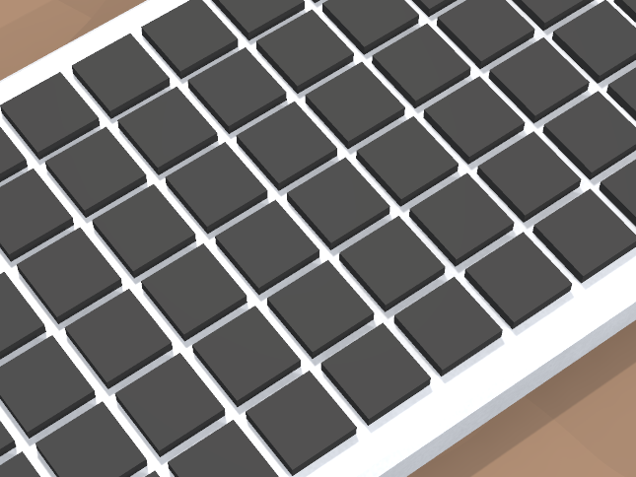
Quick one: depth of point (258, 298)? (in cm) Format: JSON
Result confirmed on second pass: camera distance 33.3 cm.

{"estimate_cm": 33.3}

